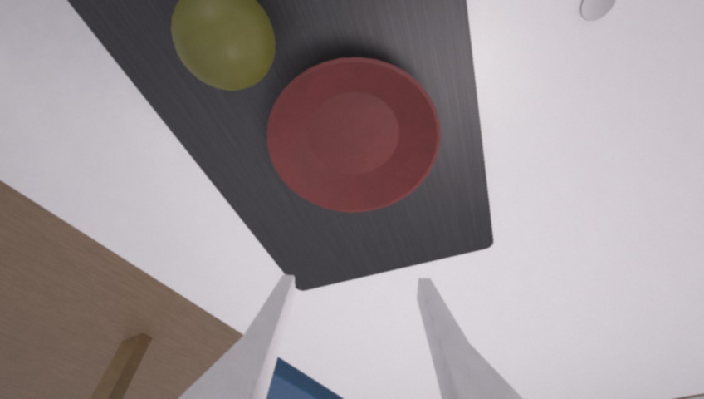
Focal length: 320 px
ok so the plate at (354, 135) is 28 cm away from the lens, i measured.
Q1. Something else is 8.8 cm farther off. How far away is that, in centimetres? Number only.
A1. 36.8

